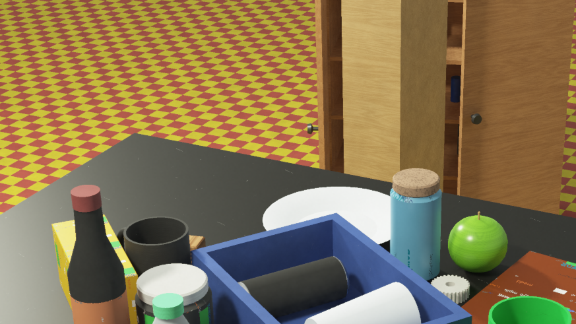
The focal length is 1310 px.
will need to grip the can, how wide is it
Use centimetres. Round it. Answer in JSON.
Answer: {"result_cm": 5}
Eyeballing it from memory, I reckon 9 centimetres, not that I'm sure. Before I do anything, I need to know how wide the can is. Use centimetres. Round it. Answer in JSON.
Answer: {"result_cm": 5}
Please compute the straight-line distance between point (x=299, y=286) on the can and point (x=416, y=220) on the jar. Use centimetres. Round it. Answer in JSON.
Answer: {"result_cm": 17}
